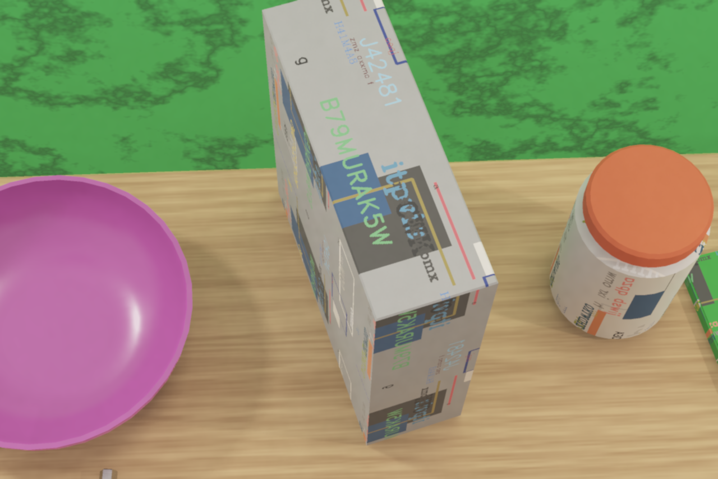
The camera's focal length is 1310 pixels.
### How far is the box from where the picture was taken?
59.2 centimetres

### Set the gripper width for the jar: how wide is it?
7.1 centimetres

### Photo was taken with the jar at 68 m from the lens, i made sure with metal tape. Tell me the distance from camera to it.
About 67.7 centimetres, going by the photo. Is 68 m a typo?

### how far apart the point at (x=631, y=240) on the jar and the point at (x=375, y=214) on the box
15.9 centimetres

